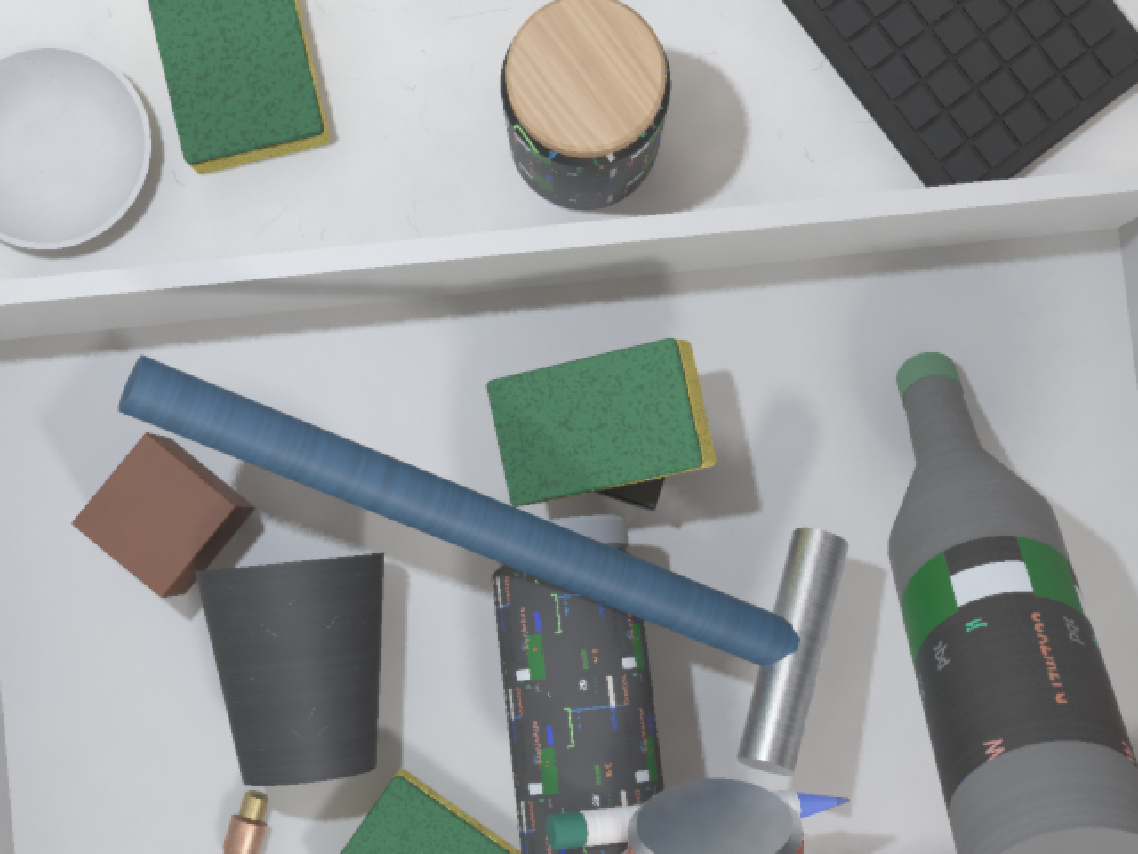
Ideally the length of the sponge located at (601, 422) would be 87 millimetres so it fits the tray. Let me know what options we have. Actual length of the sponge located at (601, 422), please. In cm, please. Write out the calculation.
Depth ≈ 86.0 cm
Edge pixels: (499, 443), (701, 399)
Size in pixels = √((701 - 499)² + (443 - 399)²) = 207 px
Focal length ≈ 1890 px
Actual size = depth × size in pixels / focal length = 86.0 × 207 / 1890 = 9.4 cm
